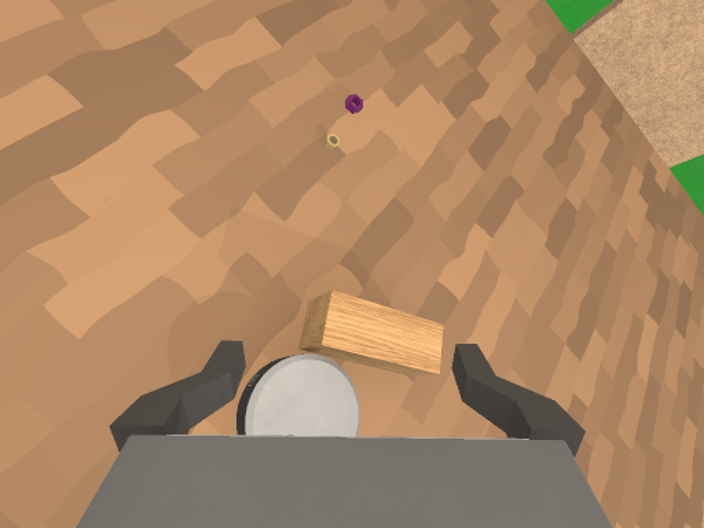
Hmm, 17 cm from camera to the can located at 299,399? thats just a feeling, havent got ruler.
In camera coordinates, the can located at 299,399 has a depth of 27 cm.
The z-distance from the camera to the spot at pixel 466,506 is 10 cm.
